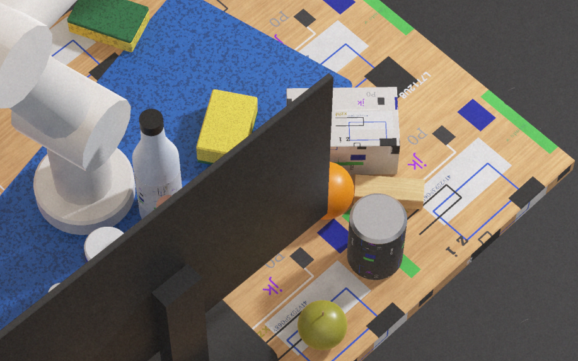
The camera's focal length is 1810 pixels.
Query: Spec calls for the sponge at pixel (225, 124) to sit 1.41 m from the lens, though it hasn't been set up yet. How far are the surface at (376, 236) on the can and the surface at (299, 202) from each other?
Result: About 0.14 m, straight-line.
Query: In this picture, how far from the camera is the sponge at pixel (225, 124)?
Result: That's 2.46 m.
